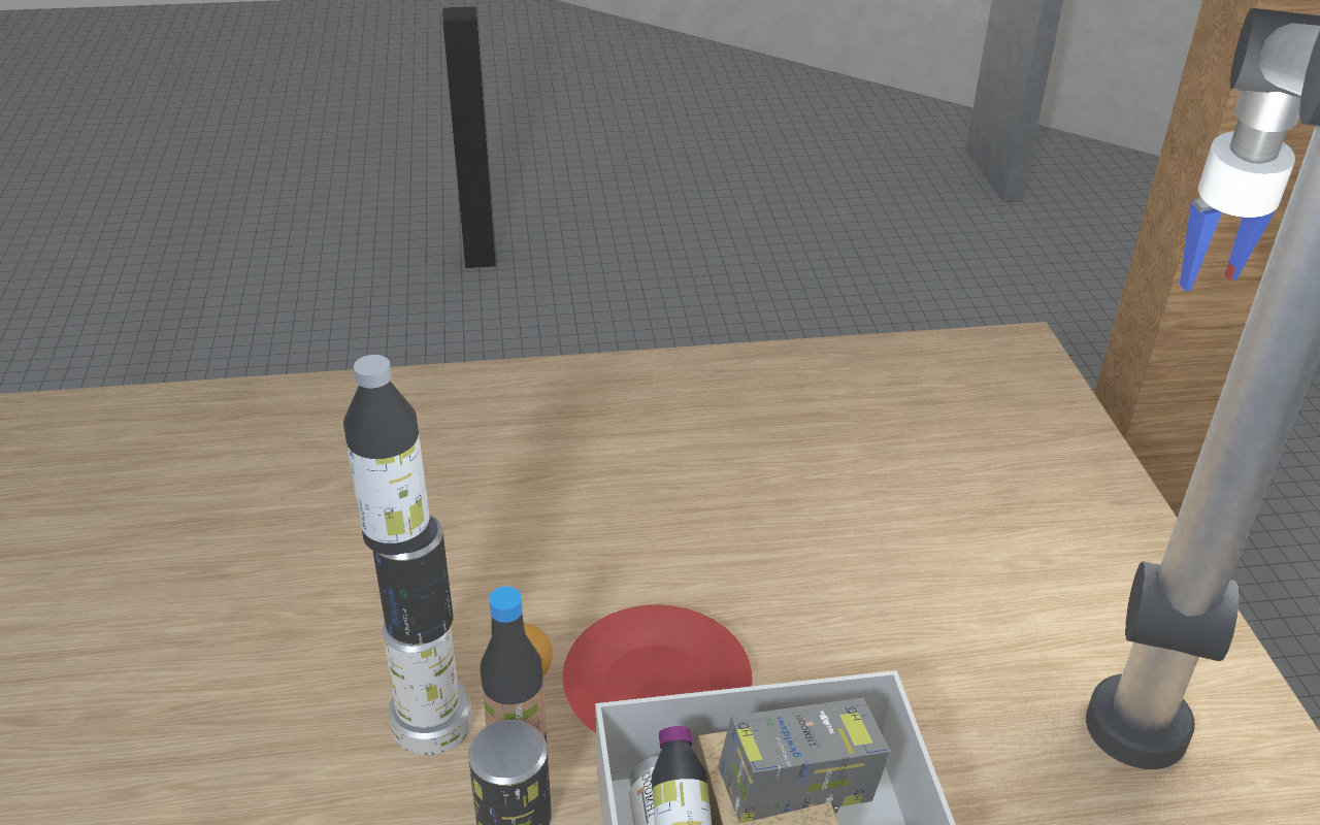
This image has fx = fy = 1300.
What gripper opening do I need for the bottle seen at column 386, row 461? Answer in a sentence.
Edge to edge, the bottle seen at column 386, row 461 spans 0.059 m.
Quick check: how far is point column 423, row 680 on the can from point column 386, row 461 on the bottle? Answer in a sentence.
The direct distance between point column 423, row 680 on the can and point column 386, row 461 on the bottle works out to 0.278 m.
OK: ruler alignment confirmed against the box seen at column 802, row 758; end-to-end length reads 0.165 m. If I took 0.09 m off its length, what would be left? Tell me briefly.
Going by the figure you gave, it's 0.075 m.
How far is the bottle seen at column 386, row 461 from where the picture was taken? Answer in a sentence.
Seen from the camera, the bottle seen at column 386, row 461 lies at a depth of 1.194 m.
